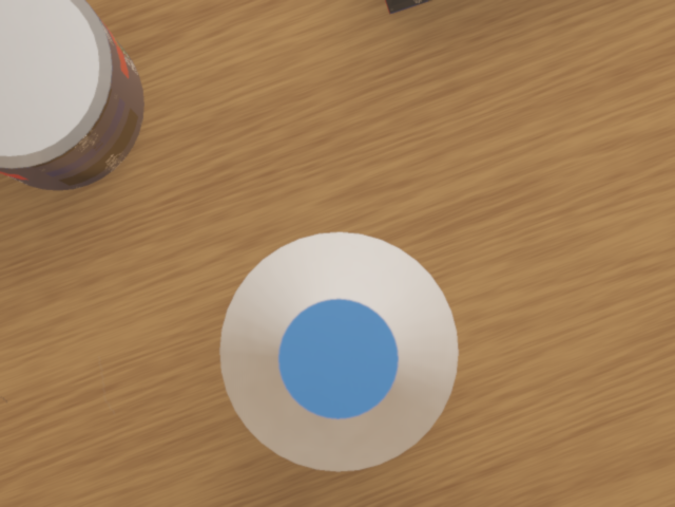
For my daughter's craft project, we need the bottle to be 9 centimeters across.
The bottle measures 7 centimeters across.
